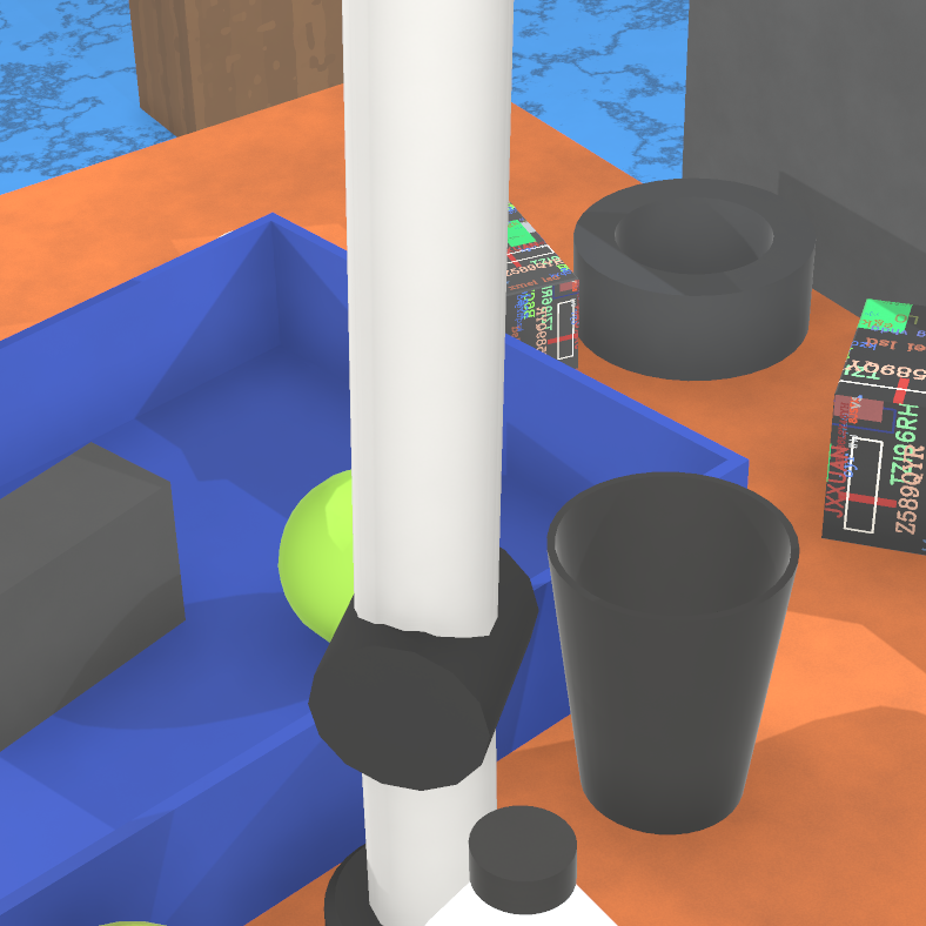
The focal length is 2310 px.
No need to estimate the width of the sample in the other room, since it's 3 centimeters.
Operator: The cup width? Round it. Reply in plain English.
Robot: Roughly 8 centimeters.
